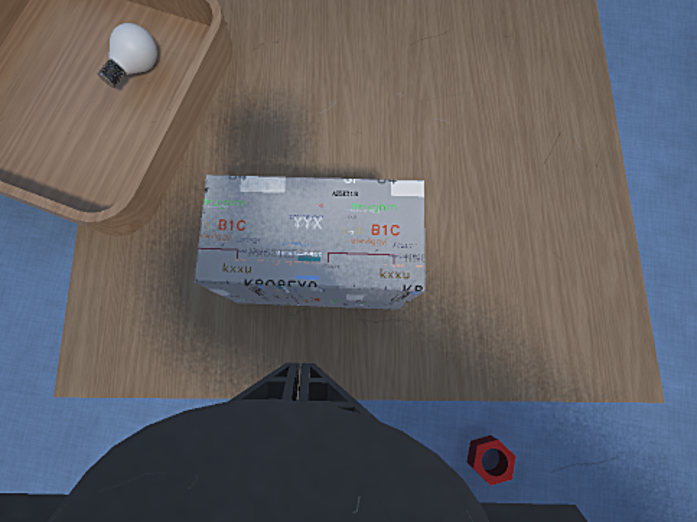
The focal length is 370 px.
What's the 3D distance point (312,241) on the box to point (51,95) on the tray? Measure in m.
0.223
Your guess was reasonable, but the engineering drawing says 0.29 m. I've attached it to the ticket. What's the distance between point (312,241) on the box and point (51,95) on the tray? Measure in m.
0.29
